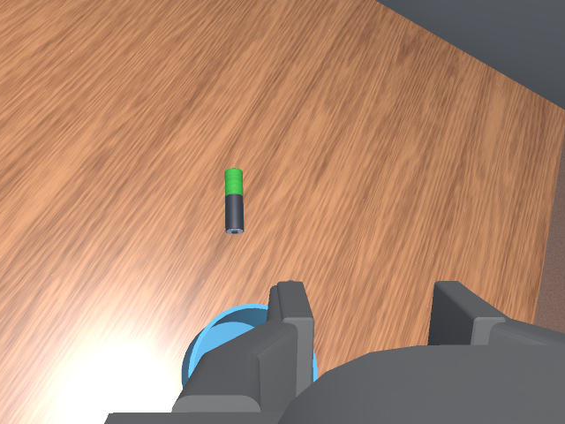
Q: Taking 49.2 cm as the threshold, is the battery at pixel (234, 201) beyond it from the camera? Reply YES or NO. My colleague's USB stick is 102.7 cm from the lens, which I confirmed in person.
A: NO
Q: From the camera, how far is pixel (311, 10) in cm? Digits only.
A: 54.6
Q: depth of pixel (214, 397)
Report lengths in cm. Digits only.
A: 7.1
